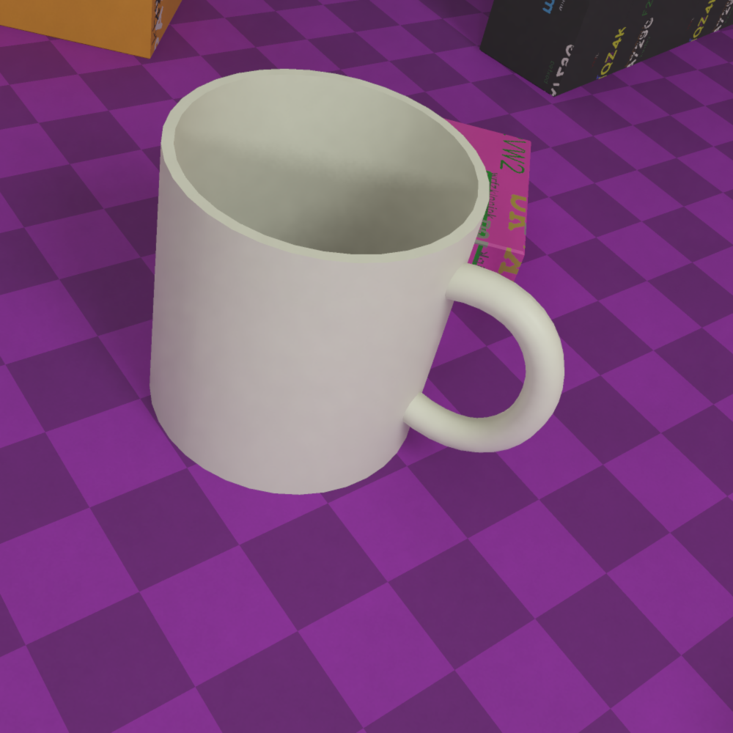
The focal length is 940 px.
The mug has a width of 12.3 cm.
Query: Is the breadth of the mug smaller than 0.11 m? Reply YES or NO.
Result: NO
